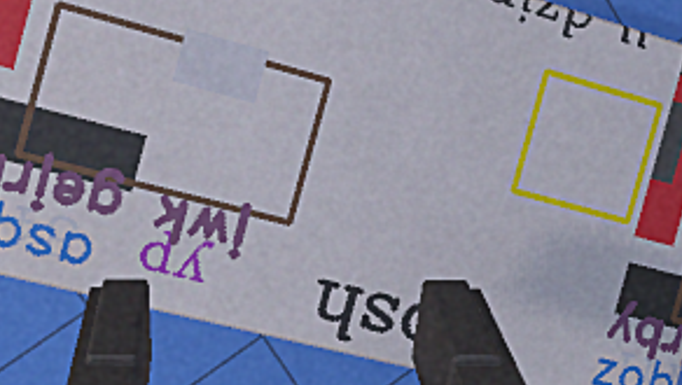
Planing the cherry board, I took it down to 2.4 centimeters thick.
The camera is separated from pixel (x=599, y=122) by 20 centimeters.
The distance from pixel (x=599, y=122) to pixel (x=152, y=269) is 11.5 centimeters.
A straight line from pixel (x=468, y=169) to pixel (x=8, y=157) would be 10.8 centimeters long.
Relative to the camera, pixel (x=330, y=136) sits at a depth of 18.1 centimeters.
